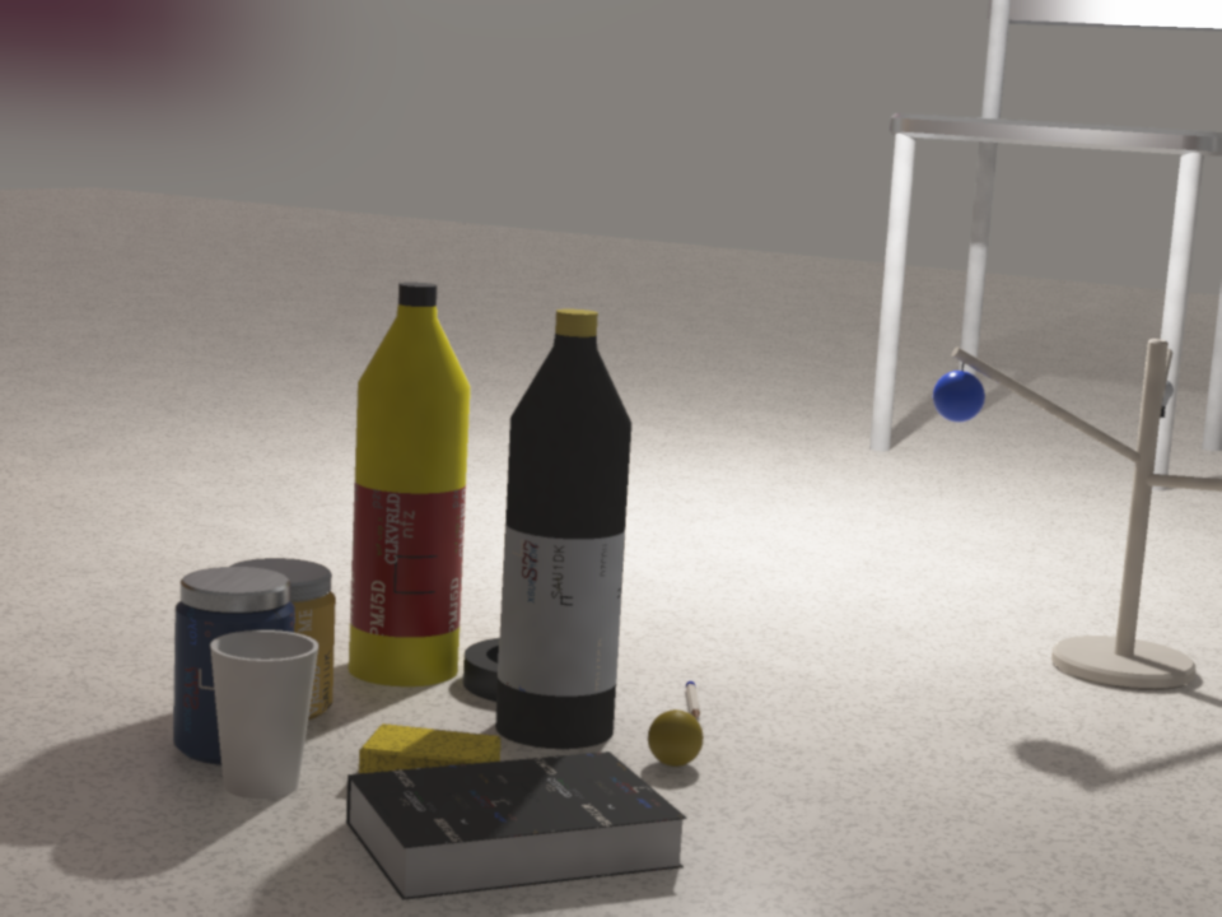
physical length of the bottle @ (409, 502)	31 cm.
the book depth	115 cm.
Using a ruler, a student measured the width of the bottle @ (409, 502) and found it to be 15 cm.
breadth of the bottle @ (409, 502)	15 cm.
